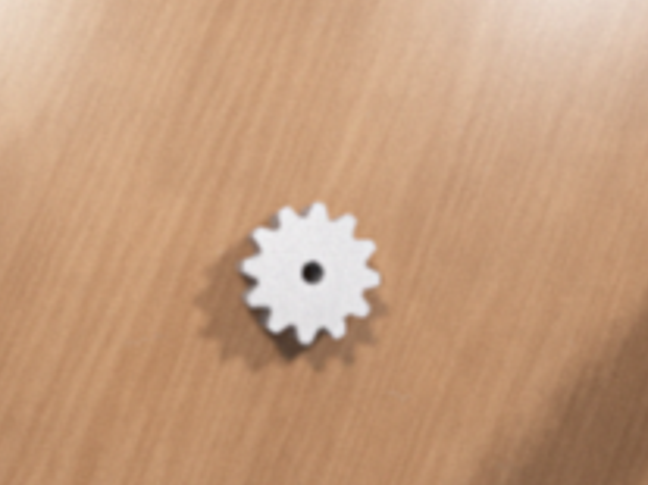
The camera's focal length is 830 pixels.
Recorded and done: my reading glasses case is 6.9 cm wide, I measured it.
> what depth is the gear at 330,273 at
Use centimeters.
The depth is 29.8 cm.
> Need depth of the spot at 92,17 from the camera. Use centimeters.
Estimated at 30.6 cm.
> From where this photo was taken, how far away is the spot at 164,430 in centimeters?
30.6 cm.
